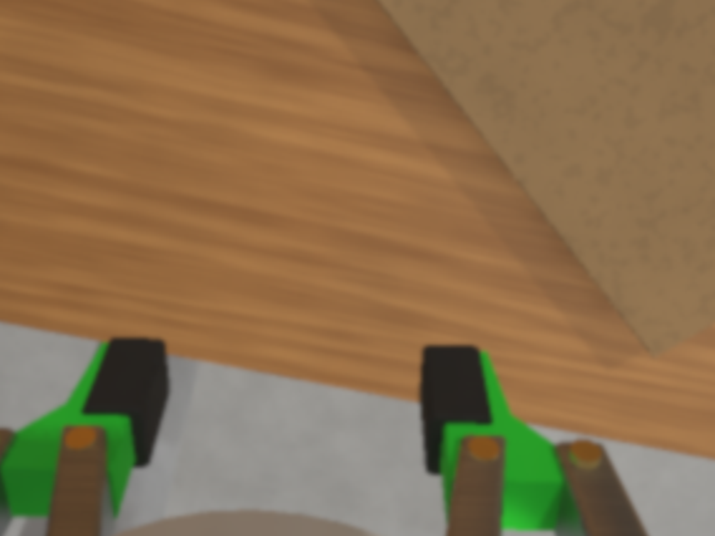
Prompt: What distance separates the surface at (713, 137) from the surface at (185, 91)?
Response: 152 mm

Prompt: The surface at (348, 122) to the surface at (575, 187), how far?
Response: 69 mm

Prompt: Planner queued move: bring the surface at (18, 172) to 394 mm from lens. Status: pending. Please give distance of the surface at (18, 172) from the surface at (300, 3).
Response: 104 mm

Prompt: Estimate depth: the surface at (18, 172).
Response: 269 mm

